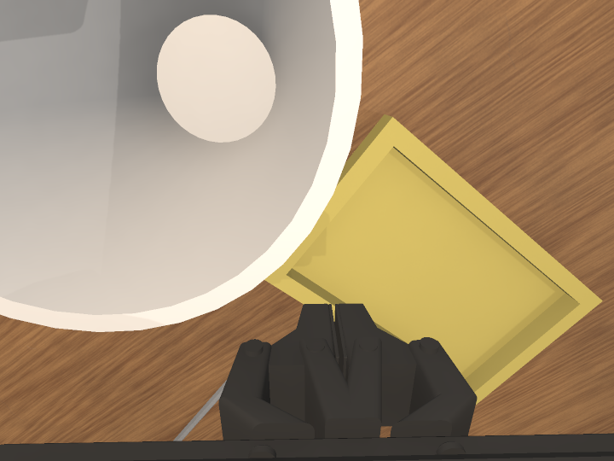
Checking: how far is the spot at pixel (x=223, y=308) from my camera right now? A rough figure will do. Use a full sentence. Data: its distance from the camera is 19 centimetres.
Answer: In camera coordinates, the spot at pixel (x=223, y=308) has a depth of 19 centimetres.
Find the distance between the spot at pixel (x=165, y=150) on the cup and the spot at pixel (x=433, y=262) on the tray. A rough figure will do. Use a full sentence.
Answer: The straight-line distance between the spot at pixel (x=165, y=150) on the cup and the spot at pixel (x=433, y=262) on the tray is 14 centimetres.
